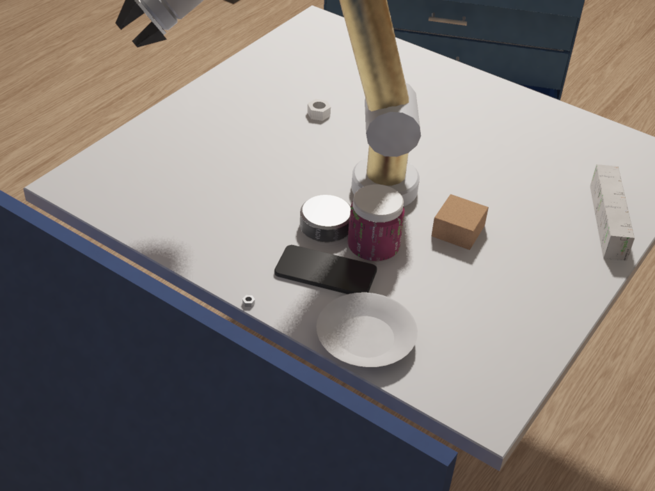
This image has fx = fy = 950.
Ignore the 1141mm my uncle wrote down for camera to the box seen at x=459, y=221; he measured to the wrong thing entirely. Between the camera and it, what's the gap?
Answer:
around 1510mm
